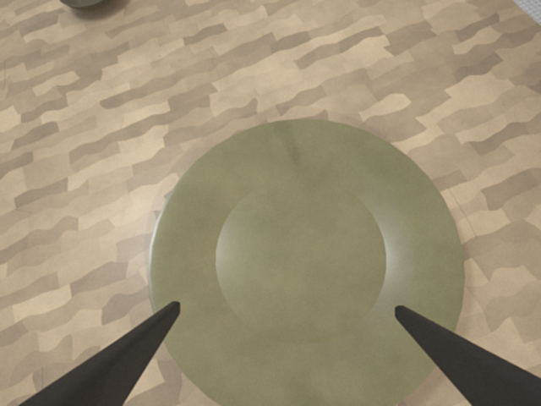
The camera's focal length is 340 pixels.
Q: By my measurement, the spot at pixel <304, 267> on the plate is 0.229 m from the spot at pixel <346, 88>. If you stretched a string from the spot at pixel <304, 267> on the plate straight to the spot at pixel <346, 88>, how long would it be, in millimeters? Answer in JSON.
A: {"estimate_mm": 229}
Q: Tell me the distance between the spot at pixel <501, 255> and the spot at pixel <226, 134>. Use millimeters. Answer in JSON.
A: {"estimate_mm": 315}
